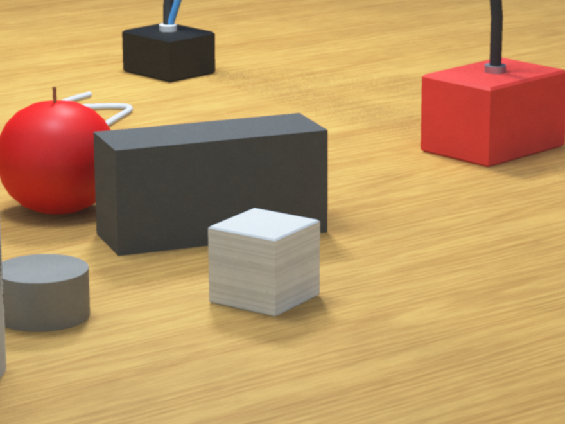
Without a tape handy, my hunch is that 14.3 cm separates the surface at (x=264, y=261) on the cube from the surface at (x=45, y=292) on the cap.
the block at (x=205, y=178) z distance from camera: 120.6 cm.
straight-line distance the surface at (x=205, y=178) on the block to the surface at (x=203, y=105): 37.1 cm.
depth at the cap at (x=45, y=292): 106.5 cm.
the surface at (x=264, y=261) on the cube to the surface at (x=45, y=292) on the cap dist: 12 cm.
